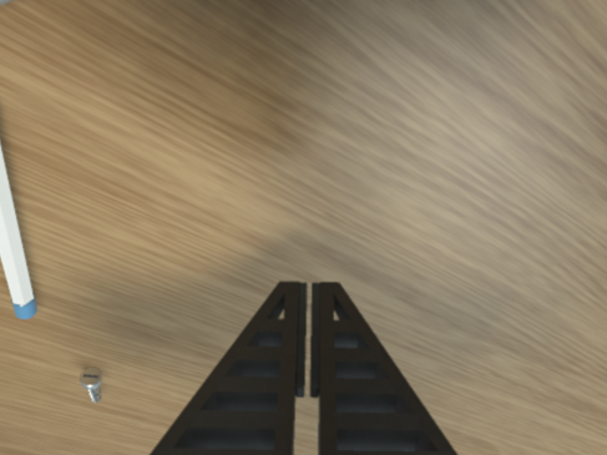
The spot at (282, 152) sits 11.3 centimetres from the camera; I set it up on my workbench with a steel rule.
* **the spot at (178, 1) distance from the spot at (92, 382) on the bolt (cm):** 15.3
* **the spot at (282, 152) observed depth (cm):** 11.3
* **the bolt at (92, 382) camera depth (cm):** 19.5
